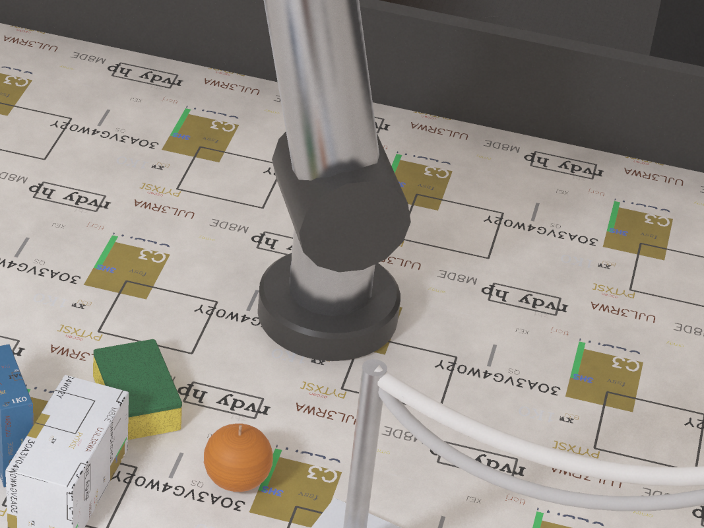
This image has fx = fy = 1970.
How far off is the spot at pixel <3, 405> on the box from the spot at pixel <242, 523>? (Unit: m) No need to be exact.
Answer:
Close to 0.2 metres.
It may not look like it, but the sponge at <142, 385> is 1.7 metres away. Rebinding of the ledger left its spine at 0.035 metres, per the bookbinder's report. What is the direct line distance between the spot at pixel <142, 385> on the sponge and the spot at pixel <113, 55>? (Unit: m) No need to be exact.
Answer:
I get 0.6 metres.
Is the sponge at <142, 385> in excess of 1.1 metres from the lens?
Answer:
yes
